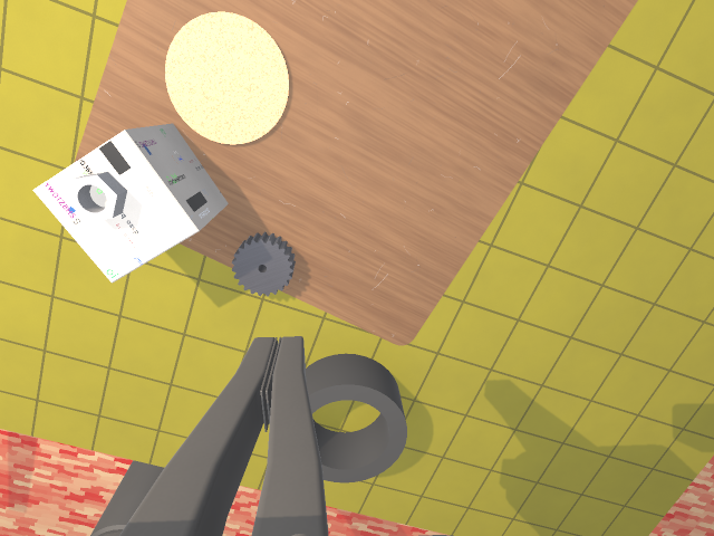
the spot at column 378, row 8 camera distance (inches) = 12
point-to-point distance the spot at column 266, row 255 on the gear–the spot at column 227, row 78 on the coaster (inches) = 5
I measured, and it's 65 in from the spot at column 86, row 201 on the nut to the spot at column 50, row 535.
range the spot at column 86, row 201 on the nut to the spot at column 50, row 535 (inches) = 65
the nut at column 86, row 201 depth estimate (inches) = 10
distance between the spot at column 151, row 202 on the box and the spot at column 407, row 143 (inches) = 8
